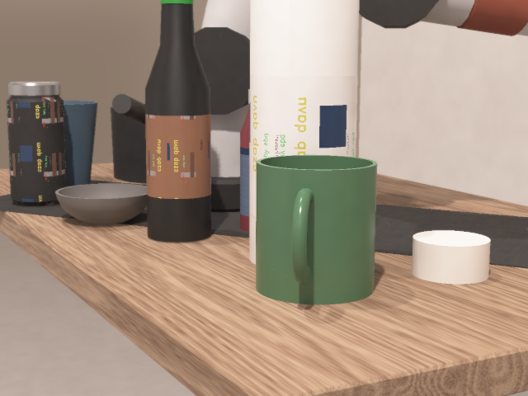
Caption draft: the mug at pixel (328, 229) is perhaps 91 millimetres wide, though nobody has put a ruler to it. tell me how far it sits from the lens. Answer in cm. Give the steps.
Physical size ~ 8.5 cm
Edges: (256, 229), (374, 229)
Size in the image = 374 - 256 = 118 px
Focal length ~ 890 px
Depth = focal length * physical size / size in the image = 890 * 8.5 / 118 = 64.1 cm
